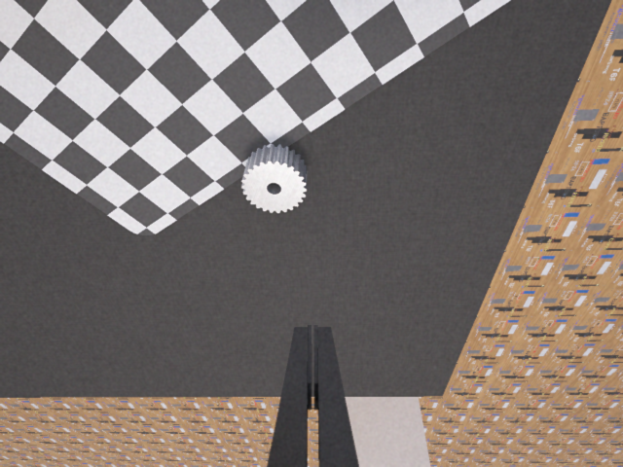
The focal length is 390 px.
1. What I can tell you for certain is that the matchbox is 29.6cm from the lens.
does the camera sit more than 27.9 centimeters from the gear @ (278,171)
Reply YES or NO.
NO
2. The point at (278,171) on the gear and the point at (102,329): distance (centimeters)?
25.9 centimeters
